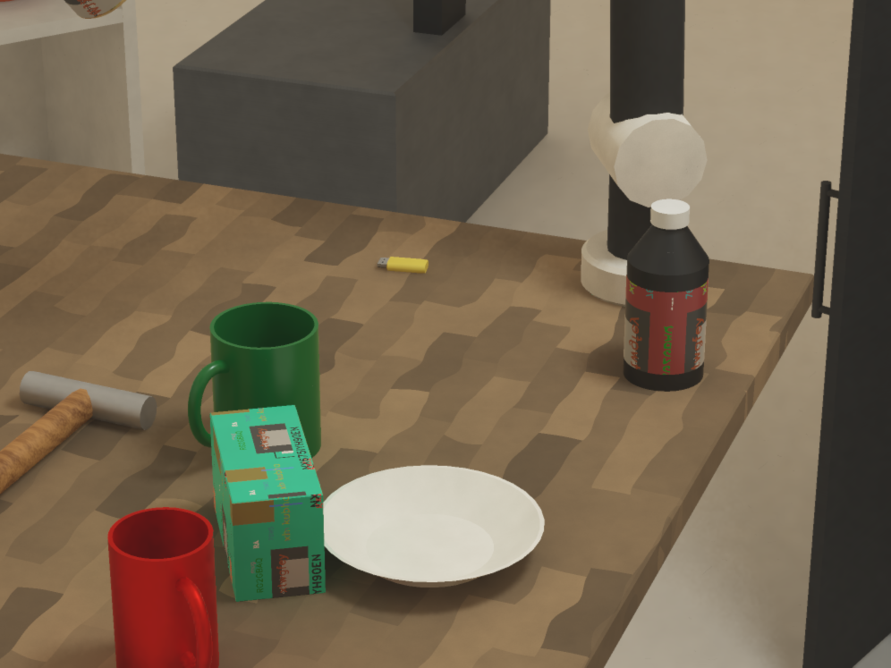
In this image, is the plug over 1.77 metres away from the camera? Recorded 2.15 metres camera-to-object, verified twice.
yes
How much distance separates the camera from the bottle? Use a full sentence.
The range from the camera to the bottle is 1.9 metres.
